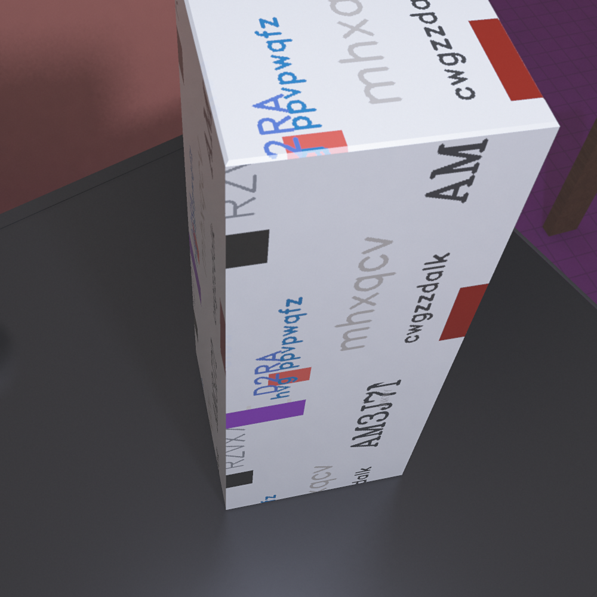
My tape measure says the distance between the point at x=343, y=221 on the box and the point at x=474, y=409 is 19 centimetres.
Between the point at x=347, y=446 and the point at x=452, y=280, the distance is 9.9 centimetres.
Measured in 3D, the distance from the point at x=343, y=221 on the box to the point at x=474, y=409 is 19 centimetres.
